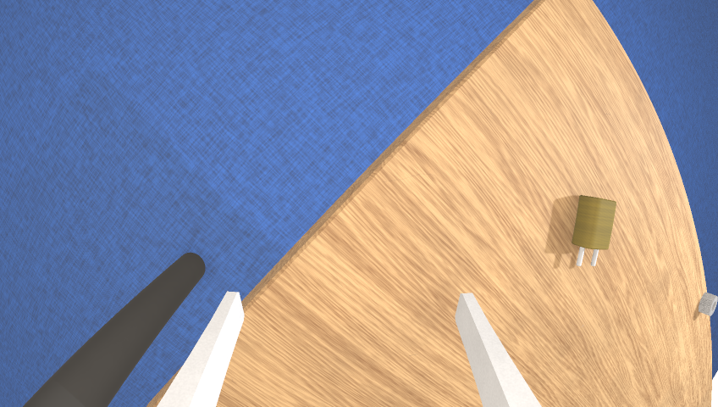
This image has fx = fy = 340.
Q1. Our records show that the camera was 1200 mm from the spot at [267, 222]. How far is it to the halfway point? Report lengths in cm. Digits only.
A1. 60

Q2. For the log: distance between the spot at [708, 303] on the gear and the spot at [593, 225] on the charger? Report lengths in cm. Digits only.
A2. 46.3

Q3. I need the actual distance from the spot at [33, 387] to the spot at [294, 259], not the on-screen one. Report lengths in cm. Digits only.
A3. 216.7

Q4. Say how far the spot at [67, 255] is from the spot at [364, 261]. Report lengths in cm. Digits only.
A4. 148.9

